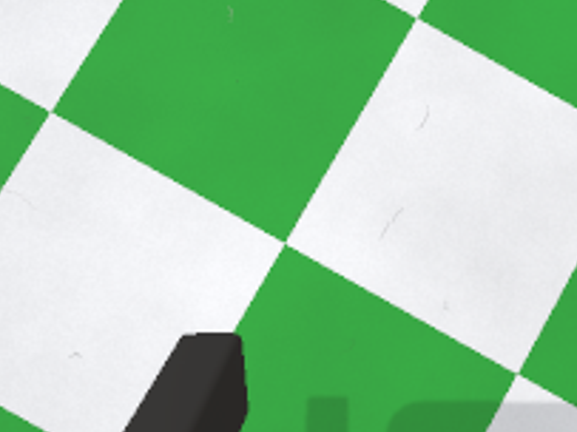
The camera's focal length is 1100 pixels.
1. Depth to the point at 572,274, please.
0.237m.
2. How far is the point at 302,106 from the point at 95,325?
0.064m.
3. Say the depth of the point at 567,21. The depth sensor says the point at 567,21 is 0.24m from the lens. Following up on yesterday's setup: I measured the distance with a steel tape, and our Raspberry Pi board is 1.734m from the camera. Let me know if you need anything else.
0.24m.
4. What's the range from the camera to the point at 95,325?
0.246m.
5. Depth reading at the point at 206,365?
0.131m.
